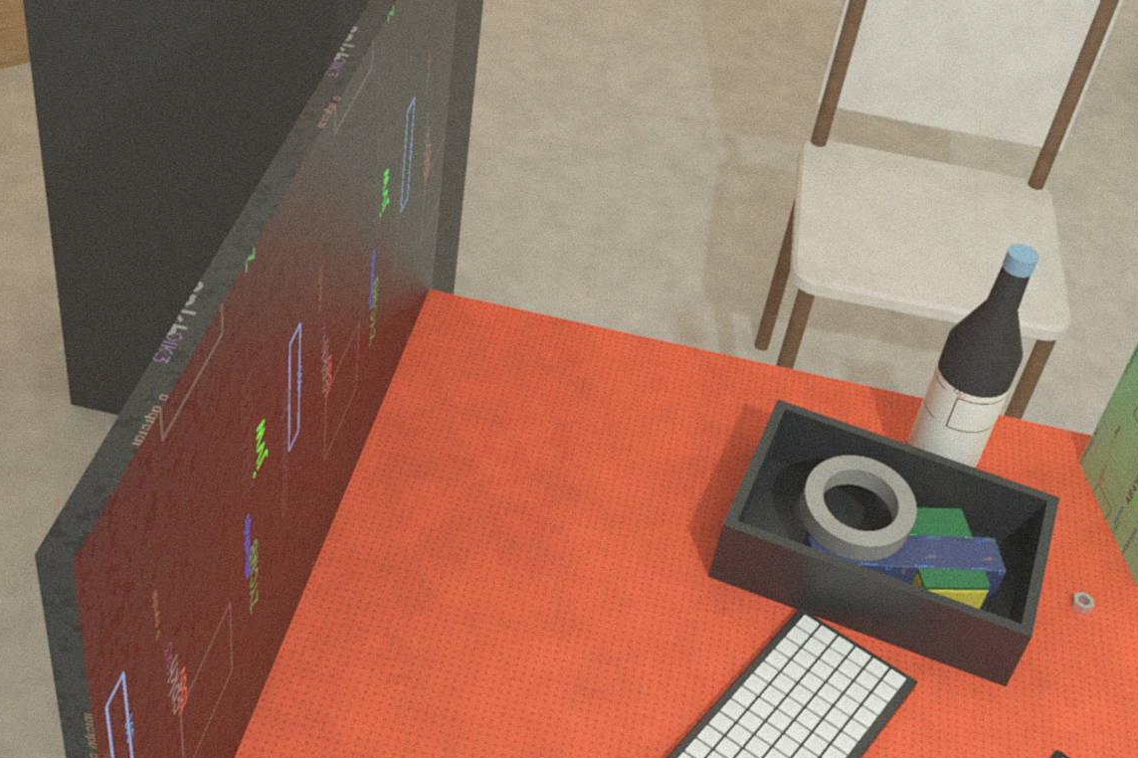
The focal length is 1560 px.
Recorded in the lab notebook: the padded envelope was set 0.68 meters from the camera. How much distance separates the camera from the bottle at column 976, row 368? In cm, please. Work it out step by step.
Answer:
Actual span: about 7.3 cm
Edge pixels: (948, 337), (1018, 364)
Span in pixels = sqrt((1018 - 948)^2 + (364 - 337)^2) = 75 px
Depth = focal length * actual span / span in pixels = 1560 * 7.3 / 75 = 151.8 cm
